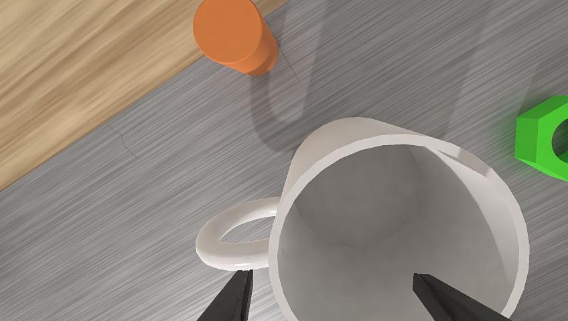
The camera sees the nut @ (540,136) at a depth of 19 cm.
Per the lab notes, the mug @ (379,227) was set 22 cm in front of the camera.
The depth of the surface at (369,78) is 21.1 cm.
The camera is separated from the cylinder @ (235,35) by 14.1 cm.
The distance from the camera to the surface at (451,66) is 20.7 cm.
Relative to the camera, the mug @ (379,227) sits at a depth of 22 cm.
